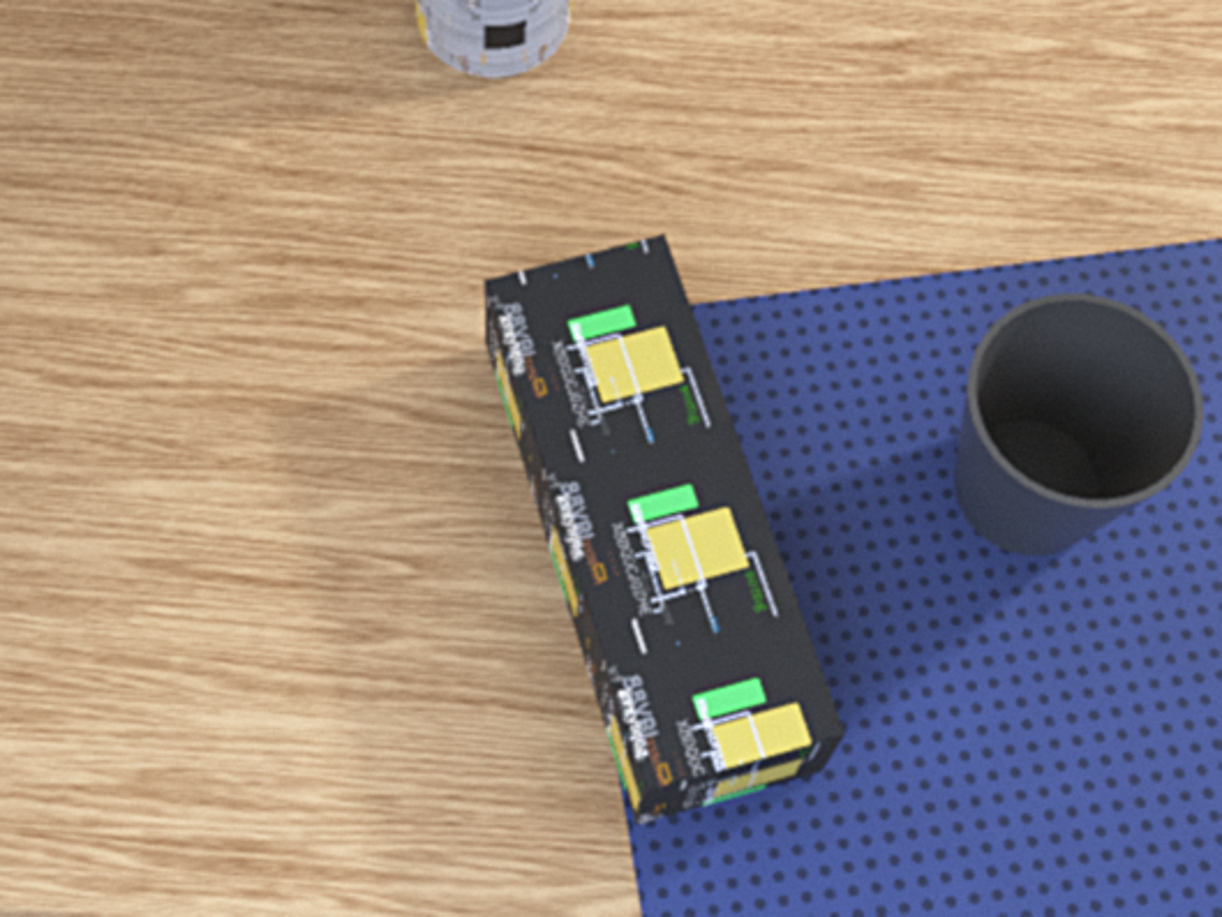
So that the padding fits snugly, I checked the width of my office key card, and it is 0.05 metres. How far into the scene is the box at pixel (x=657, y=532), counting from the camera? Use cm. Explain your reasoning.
Real span ≈ 8.4 cm
Edge pixels: (552, 557), (757, 493)
Apparent span = √((757 − 552)² + (557 − 493)²) = 215 px
Focal length ≈ 2070 px
Depth = focal length × real span ÷ apparent span = 2070 × 8.4 ÷ 215 = 80.9 cm
